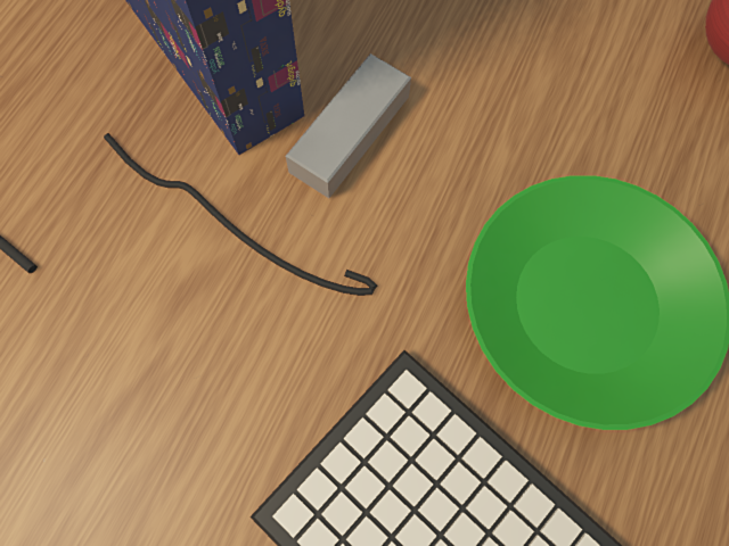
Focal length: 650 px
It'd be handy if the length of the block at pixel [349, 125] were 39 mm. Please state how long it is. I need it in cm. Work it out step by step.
Depth ≈ 43.4 cm
Endpoints: (304, 181), (393, 67)
Size in the image = sqrt((393 - 304)^2 + (181 - 67)^2) = 145 px
Actual size = depth * size in the image / focal length = 43.4 * 145 / 650 = 9.7 cm
